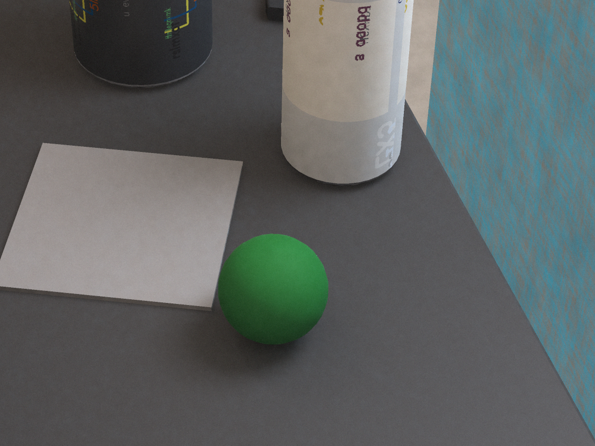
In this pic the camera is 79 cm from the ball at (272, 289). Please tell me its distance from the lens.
79 cm.

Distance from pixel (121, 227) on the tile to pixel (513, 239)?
135.4 cm.

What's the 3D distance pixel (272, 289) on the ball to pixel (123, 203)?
14.9 cm.

